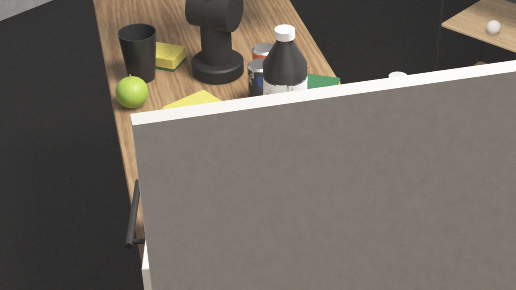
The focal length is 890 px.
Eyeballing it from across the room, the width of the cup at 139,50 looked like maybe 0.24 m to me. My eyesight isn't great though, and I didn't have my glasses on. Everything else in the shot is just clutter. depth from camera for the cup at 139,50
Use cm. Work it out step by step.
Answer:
Real span ≈ 7.3 cm
Edges: (122, 52), (155, 53)
Span in pixels = √((155 − 122)² + (53 − 52)²) = 33 px
Distance = focal length × real span ÷ span in pixels = 890 × 7.3 ÷ 33 = 196.9 cm
